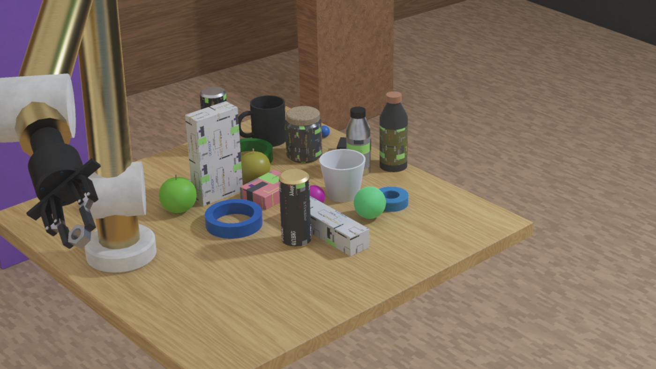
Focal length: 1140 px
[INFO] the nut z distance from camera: 1.46 m.
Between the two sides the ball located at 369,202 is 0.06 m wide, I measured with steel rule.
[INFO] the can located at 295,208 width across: 0.05 m.
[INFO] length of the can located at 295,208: 0.15 m.
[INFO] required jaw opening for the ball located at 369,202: 0.06 m.
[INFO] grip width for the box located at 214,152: 0.1 m.
